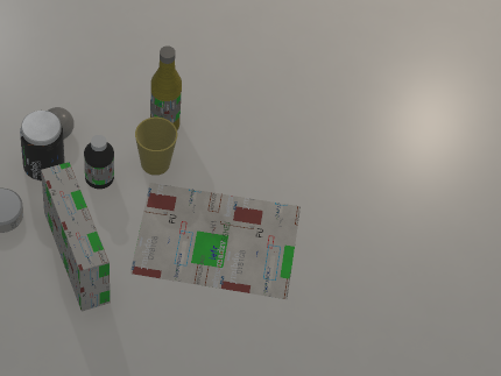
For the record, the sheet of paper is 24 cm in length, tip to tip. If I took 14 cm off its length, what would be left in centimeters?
10 cm.
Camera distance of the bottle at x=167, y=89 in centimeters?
239 cm.
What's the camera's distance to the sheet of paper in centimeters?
237 cm.
